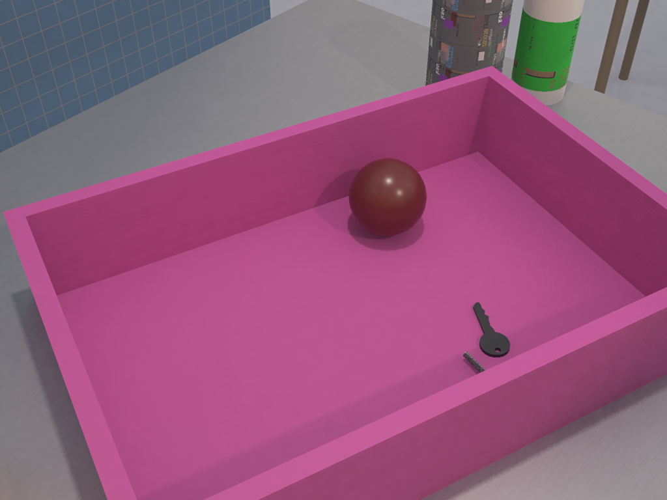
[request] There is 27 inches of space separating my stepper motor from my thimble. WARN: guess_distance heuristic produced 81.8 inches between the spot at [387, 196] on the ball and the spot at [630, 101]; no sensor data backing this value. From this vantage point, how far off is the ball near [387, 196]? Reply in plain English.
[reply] About 21.8 inches from the camera.
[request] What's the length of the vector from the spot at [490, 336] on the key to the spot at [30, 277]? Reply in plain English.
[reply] Around 11.2 inches.
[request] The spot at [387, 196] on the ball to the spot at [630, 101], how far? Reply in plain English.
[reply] Approximately 76.6 inches.
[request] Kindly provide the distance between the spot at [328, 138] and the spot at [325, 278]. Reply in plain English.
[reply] They're about 4.1 inches apart.
